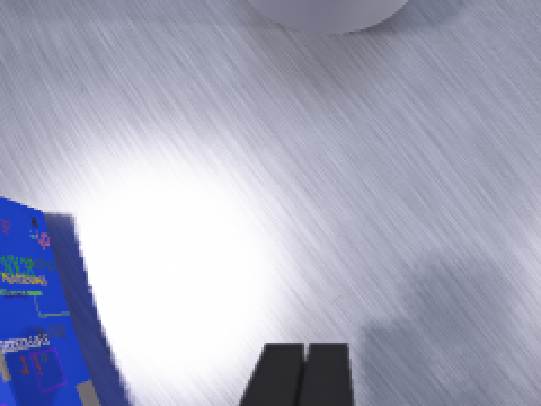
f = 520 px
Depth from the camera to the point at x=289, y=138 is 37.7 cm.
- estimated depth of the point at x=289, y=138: 37.7 cm
